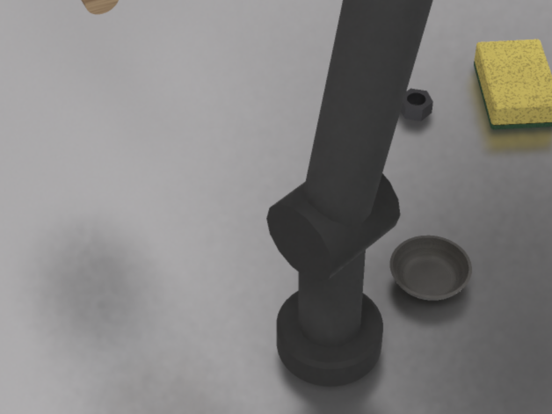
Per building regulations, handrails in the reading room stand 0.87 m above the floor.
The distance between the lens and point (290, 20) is 1.39 m.
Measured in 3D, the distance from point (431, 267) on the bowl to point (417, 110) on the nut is 0.21 m.
